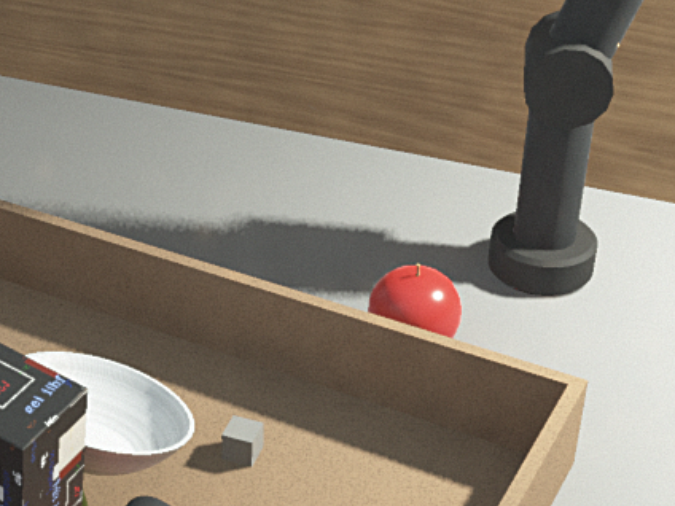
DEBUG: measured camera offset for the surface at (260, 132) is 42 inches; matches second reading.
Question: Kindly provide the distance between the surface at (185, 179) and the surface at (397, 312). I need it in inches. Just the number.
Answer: 9.5

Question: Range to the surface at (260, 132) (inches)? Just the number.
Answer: 42

